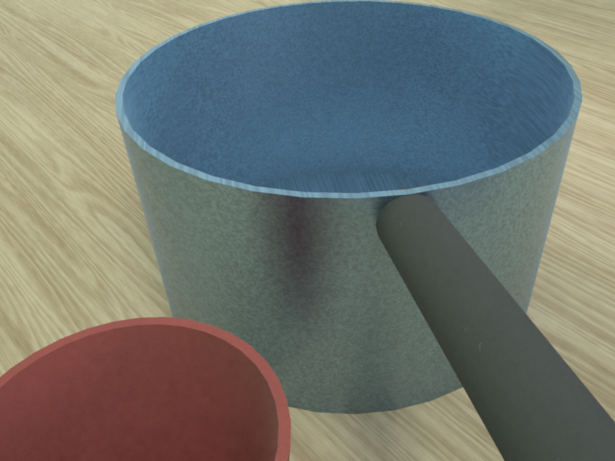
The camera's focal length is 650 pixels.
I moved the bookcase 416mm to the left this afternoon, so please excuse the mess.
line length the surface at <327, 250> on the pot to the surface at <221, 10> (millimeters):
555
